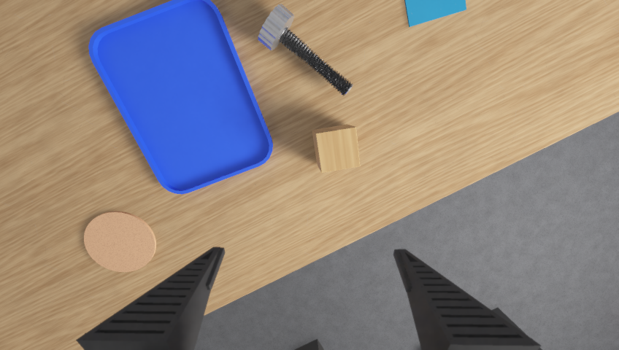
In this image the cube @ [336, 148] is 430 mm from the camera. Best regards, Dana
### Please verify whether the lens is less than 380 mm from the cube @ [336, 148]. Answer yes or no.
no

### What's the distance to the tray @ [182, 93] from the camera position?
~449 mm

